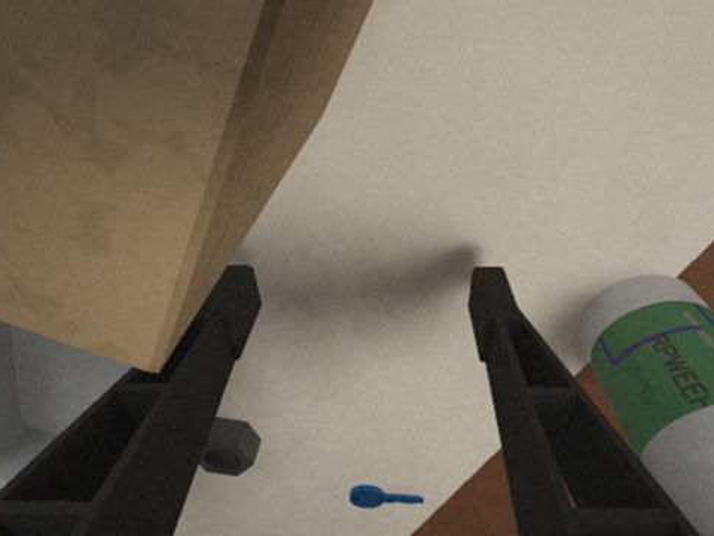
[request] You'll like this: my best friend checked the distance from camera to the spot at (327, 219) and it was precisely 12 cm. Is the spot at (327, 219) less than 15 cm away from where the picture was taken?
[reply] Yes
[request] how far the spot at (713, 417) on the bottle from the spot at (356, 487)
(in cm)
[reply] About 16 cm
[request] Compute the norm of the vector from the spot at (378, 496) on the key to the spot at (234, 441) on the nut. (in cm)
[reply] About 8 cm
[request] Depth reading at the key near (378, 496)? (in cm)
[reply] About 20 cm
